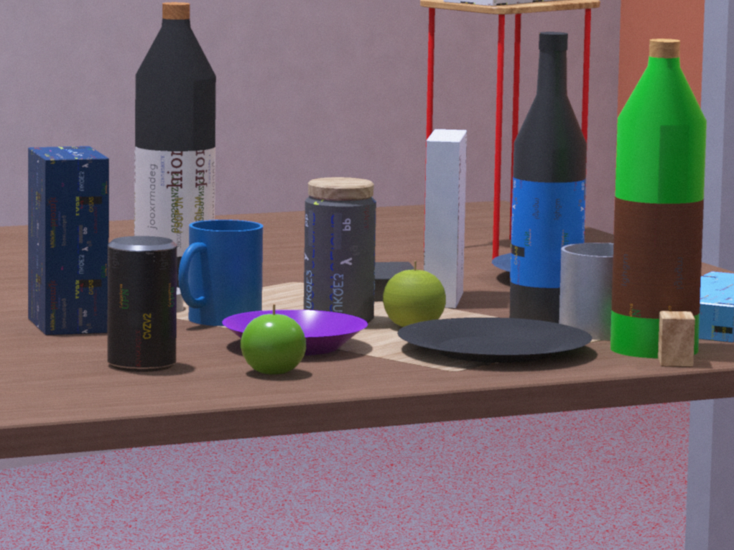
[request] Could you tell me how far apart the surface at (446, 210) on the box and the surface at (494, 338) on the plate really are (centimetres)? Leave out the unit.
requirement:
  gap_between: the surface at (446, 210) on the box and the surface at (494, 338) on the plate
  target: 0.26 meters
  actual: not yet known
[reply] 22
